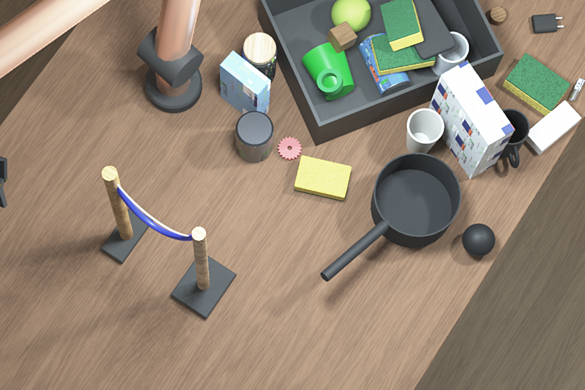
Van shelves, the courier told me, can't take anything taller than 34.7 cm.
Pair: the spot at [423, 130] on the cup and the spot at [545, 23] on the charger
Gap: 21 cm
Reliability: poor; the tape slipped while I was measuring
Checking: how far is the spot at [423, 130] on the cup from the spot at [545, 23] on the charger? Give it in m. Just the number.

0.35

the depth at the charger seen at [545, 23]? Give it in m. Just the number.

2.91

